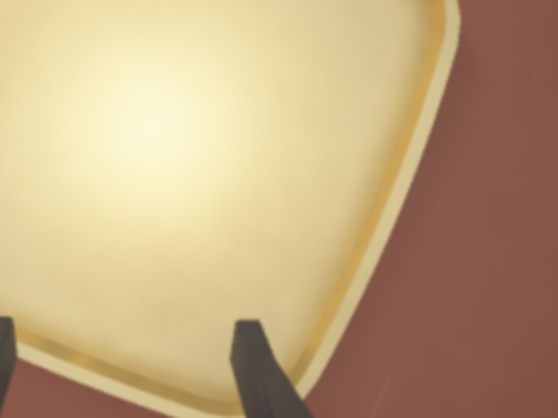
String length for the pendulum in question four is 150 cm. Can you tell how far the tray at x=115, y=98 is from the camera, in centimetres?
16.8

